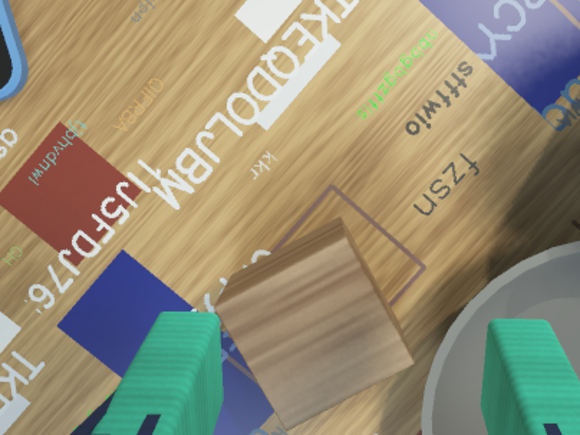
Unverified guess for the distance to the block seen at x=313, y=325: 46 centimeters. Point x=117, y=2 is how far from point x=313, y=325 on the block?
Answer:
11 centimeters
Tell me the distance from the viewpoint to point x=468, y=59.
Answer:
22 centimeters
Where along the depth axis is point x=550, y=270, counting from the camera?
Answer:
21 centimeters
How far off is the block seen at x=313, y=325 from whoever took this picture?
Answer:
19 centimeters
